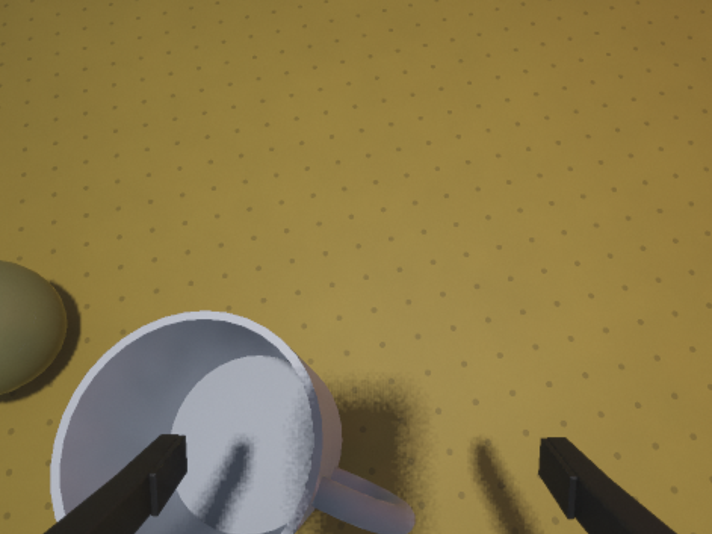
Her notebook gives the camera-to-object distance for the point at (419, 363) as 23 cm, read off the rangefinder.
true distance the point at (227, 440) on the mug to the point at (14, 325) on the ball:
11 cm
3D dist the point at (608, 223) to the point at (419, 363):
14 cm
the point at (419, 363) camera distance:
23 cm
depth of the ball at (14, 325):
20 cm
